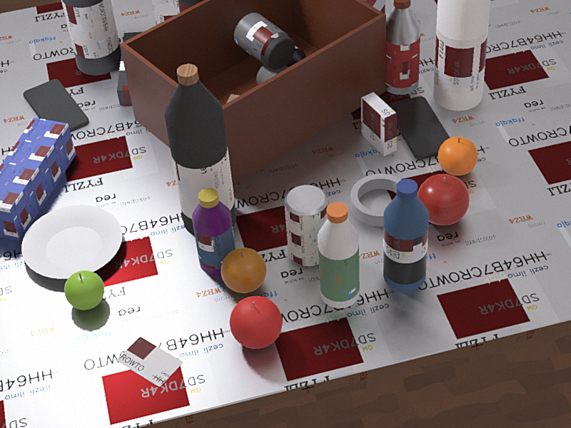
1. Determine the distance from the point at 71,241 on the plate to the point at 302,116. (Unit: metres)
Roughly 0.44 meters
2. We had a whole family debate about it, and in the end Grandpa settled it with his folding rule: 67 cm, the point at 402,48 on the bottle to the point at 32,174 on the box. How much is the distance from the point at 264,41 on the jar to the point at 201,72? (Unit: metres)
Roughly 0.17 meters
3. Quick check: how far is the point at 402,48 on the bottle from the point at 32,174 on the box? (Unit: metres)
0.67 meters
